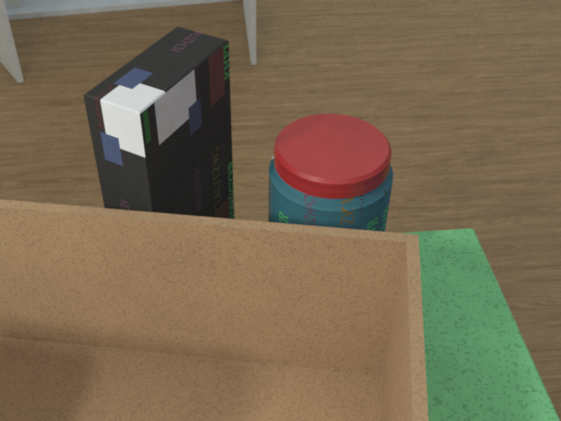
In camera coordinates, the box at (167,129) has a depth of 39 centimeters.
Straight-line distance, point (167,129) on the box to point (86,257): 9 centimeters.
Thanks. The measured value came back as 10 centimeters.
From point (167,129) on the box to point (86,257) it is 10 centimeters.
